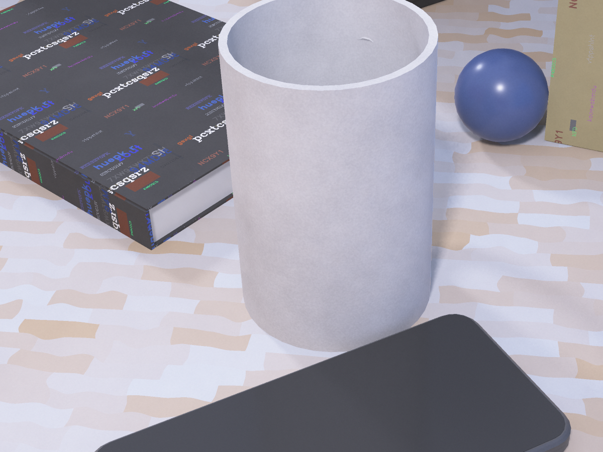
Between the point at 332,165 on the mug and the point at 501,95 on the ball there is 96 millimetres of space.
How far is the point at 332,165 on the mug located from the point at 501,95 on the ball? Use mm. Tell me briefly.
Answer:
That's given as 96 millimetres.
